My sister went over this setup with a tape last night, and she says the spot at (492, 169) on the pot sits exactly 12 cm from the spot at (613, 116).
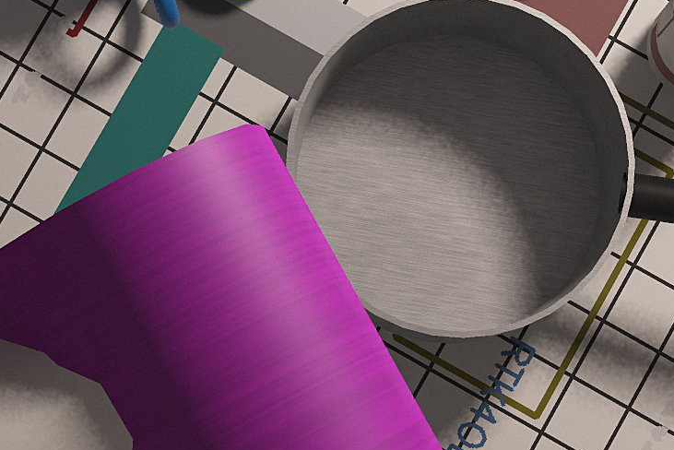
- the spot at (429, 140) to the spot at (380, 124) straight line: 3 cm
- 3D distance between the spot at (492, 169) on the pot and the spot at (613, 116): 12 cm
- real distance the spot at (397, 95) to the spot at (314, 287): 83 cm
